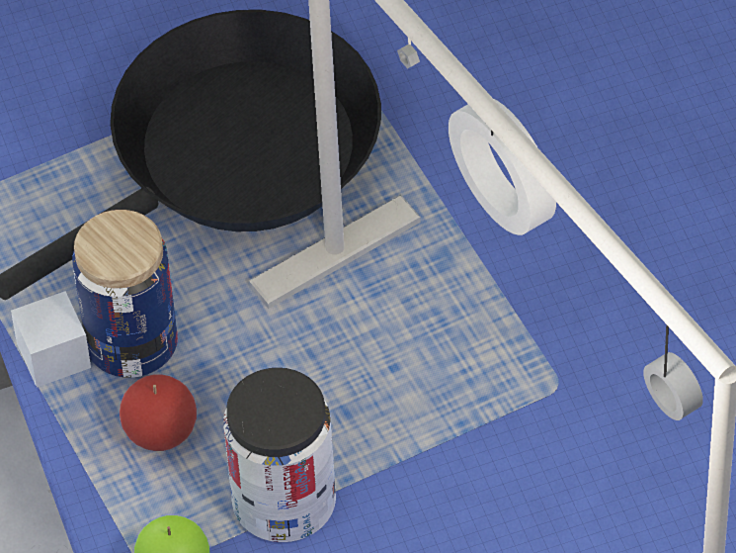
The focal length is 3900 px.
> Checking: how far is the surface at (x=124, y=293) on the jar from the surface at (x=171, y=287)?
7 cm.
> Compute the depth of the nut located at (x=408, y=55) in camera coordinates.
299 cm.
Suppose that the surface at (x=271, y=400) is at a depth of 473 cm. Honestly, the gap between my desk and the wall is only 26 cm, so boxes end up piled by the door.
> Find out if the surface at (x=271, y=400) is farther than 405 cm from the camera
Yes.
